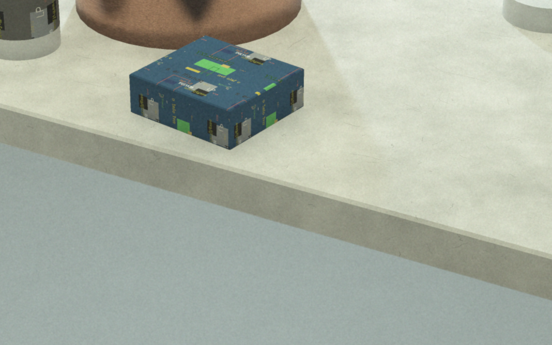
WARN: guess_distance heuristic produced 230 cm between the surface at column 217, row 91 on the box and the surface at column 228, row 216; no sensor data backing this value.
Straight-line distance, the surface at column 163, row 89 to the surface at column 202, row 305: 130.2 cm.
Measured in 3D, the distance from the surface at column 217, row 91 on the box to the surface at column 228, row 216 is 150.3 cm.
